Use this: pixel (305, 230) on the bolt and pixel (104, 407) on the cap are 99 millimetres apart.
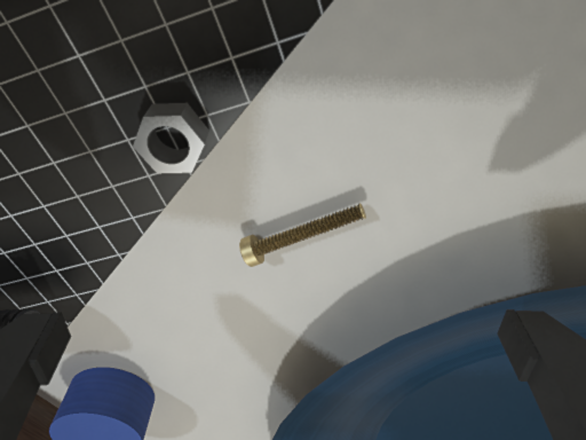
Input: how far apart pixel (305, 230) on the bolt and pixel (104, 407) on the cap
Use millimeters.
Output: 99 millimetres
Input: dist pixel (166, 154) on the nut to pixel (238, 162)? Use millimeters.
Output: 18 millimetres
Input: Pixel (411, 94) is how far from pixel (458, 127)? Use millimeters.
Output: 15 millimetres
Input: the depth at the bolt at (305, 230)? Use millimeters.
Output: 128 millimetres
